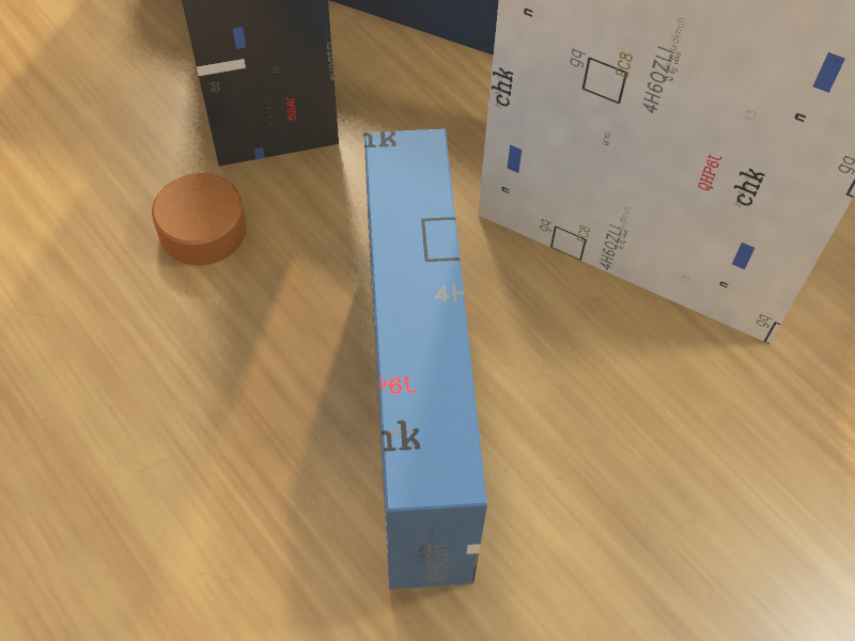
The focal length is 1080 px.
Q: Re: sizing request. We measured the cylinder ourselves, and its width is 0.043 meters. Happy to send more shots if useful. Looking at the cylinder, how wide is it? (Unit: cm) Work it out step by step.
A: Actual span = 4.3 cm (given)
So the width is 4.3 cm.
